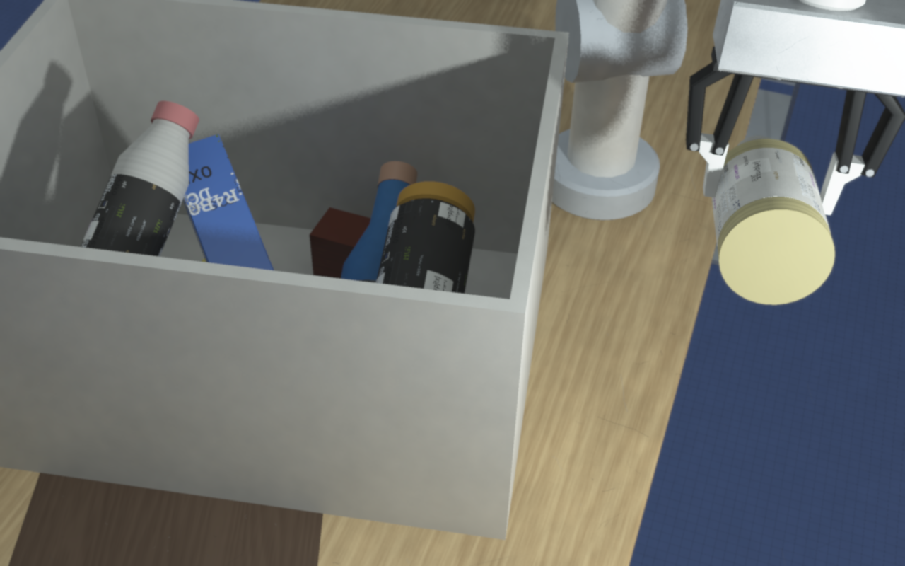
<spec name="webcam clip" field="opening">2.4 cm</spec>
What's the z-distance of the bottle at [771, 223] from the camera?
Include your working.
True size ≈ 6.0 cm
Opposite edges: (715, 226), (823, 212)
Size in pixels = √((823 − 715)² + (226 − 212)²) = 109 px
Focal length ≈ 1100 px
Depth = focal length × true size ÷ size in pixels = 1100 × 6.0 ÷ 109 = 60.6 cm
